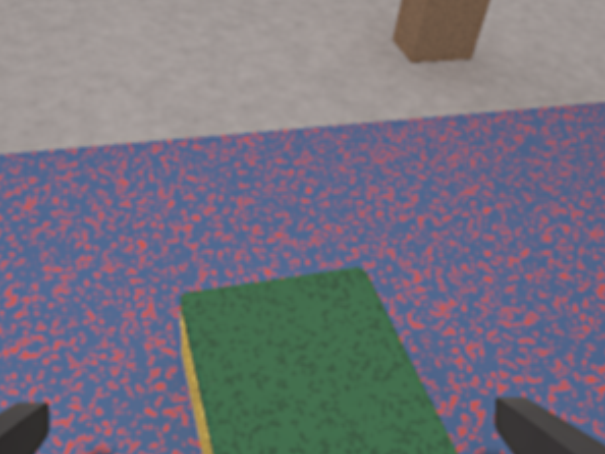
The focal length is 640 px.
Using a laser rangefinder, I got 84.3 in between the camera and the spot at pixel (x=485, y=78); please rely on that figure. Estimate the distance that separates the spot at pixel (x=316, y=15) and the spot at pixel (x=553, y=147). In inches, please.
Roughly 84.6 in.
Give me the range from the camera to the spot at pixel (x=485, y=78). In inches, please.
84.3 in.
